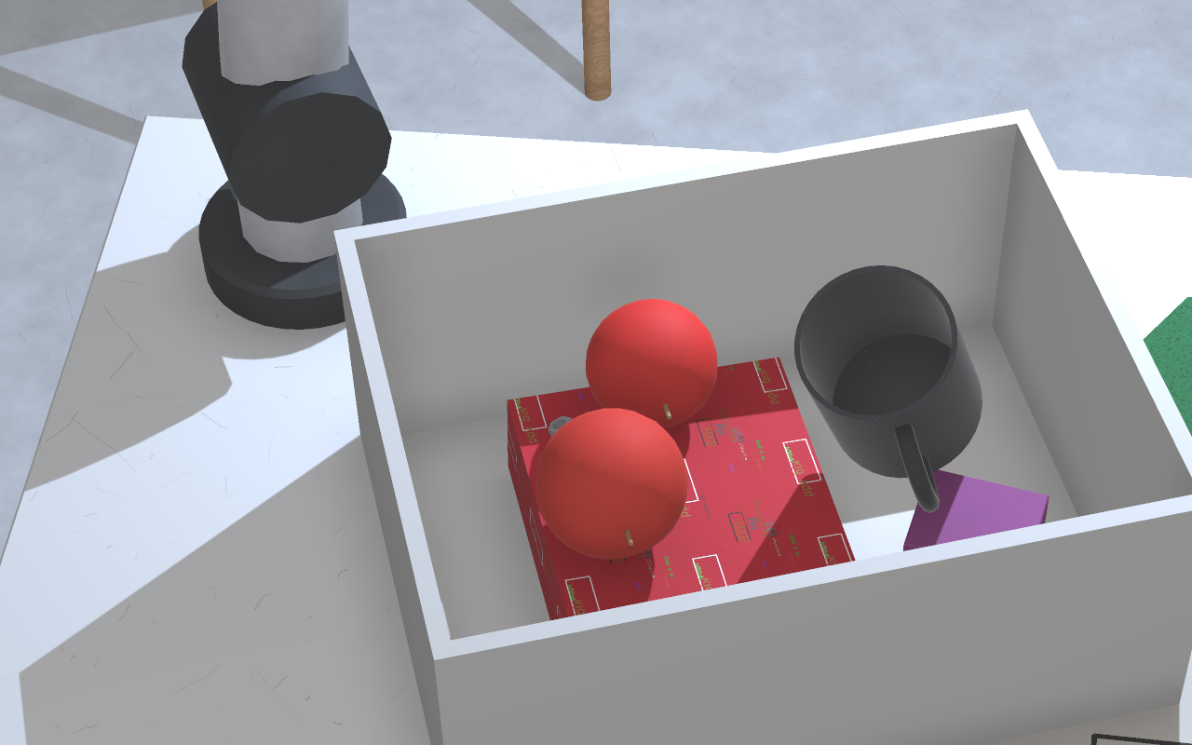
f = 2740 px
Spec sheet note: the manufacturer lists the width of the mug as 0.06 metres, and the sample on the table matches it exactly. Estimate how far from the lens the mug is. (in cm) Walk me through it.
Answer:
Physical size = 6.0 cm (as stated)
Opposite edges: (829, 427), (965, 347)
Size in the image = √((965 − 829)² + (427 − 347)²) = 158 px
Depth = focal length × physical size / size in the image = 2740 × 6.0 / 158 = 104.1 cm
